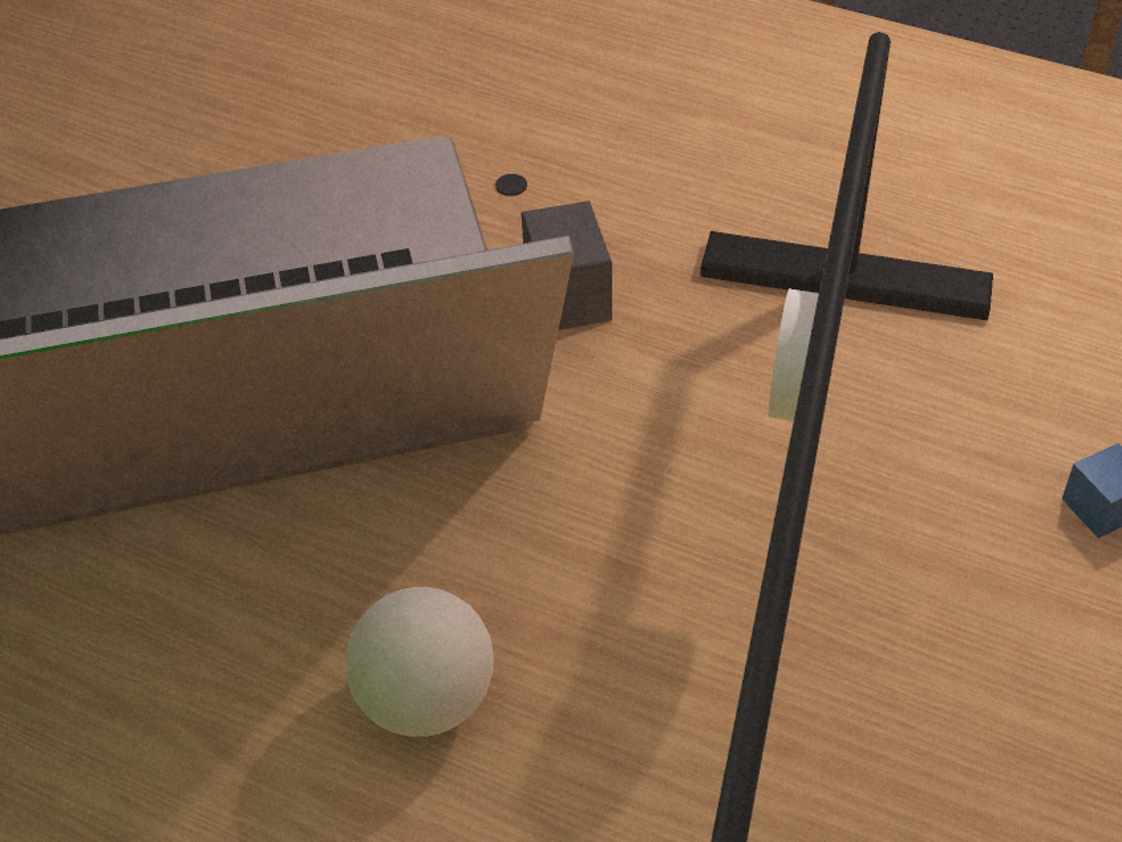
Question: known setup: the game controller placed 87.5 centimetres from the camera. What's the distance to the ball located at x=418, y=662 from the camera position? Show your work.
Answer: True span ≈ 6.1 cm
Edge pixels: (345, 662), (493, 662)
Span in pixels = 493 - 345 = 148 px
Focal length ≈ 1550 px
Distance = focal length * true span / span in pixels = 1550 * 6.1 / 148 = 63.9 cm
